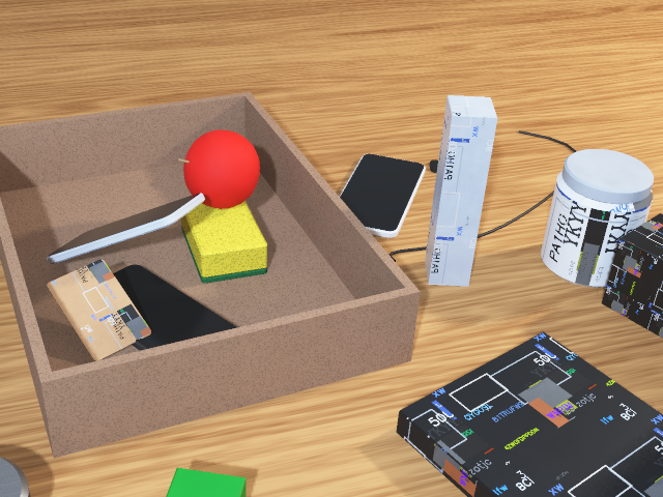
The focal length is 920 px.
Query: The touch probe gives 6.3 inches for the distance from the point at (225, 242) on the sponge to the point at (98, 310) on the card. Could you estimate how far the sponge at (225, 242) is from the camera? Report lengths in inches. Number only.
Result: 39.5
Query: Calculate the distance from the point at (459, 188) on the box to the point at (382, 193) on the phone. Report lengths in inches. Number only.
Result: 8.9
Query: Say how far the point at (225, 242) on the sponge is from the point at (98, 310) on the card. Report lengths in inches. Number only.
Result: 6.3
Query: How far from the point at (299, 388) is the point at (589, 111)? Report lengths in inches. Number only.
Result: 31.2
